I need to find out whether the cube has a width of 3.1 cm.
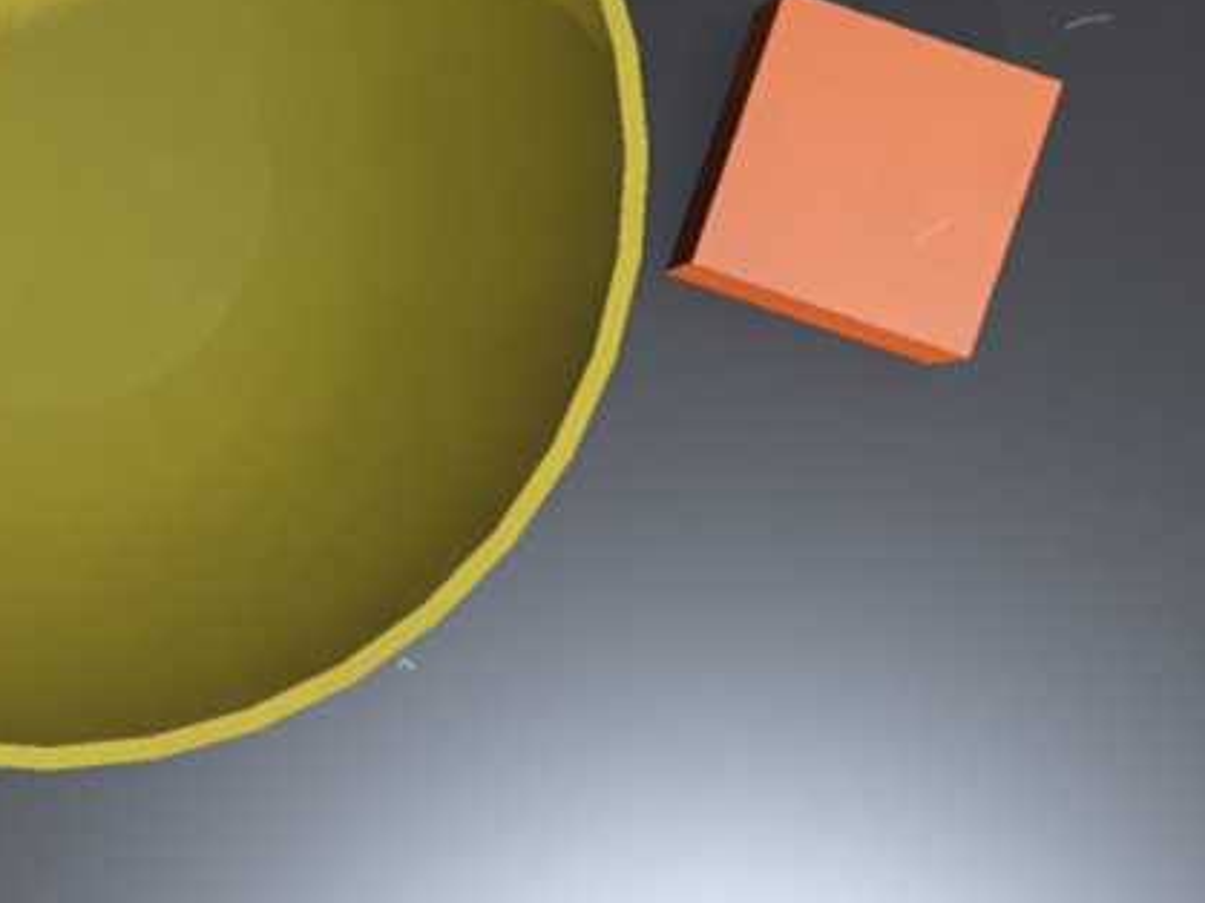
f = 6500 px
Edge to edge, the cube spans 4.6 cm.
